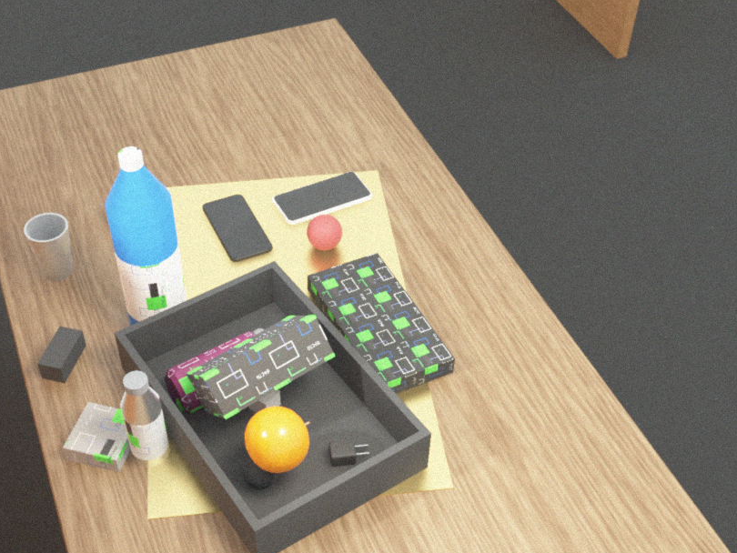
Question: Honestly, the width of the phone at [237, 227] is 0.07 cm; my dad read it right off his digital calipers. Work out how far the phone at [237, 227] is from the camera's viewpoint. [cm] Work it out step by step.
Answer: 0.07 cm can't be right, so I'll go by the picture.
Physical size ≈ 7.1 cm
Edge pixels: (218, 237), (255, 217)
Apparent size = √((255 − 218)² + (237 − 217)²) = 42 px
Focal length ≈ 1050 px
Distance = focal length × physical size ÷ apparent size = 1050 × 7.1 ÷ 42 = 177.5 cm
